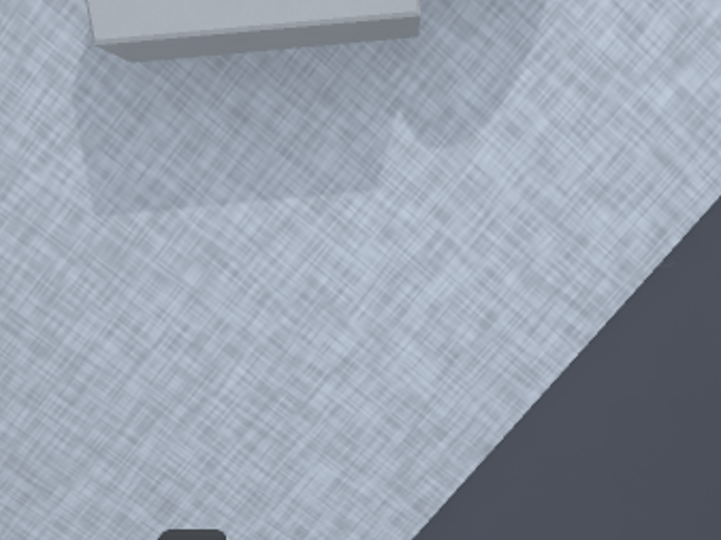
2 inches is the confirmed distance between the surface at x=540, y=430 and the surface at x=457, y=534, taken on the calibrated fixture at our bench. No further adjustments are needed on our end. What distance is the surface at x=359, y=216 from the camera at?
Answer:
approximately 8 inches
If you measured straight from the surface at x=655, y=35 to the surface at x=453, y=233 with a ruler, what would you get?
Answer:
approximately 3.6 inches
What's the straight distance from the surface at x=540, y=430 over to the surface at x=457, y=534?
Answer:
2 inches
